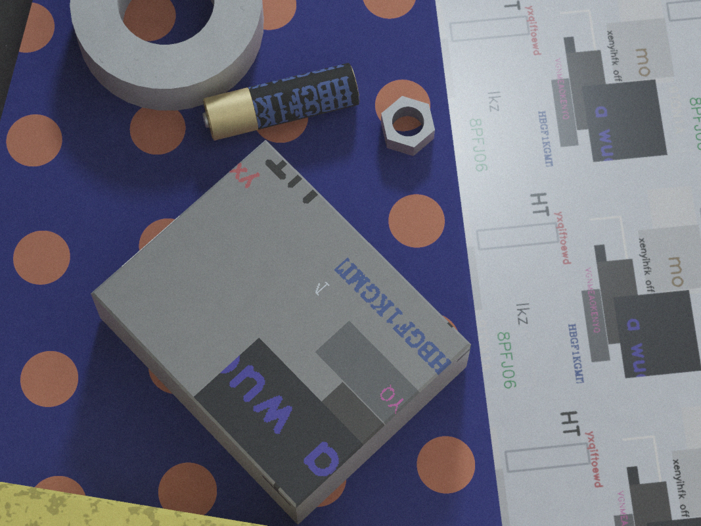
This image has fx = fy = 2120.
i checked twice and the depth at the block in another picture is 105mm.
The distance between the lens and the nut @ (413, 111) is 701mm.
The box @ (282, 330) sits 654mm from the camera.
